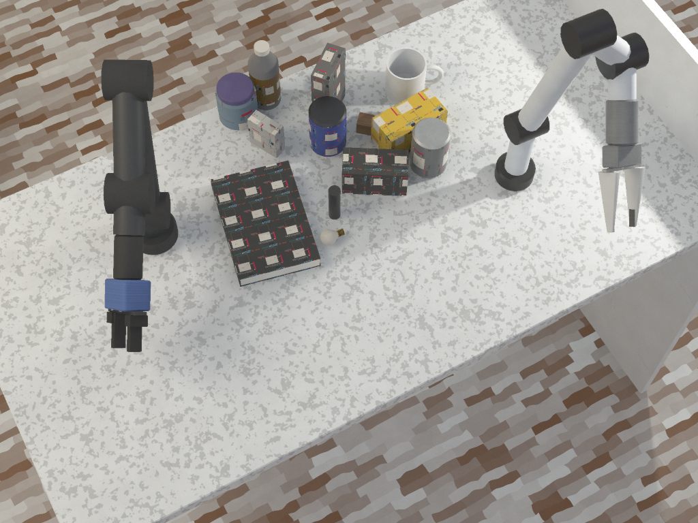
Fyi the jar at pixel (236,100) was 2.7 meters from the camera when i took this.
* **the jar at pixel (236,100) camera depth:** 2.7 meters
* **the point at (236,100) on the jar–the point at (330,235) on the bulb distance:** 0.4 meters
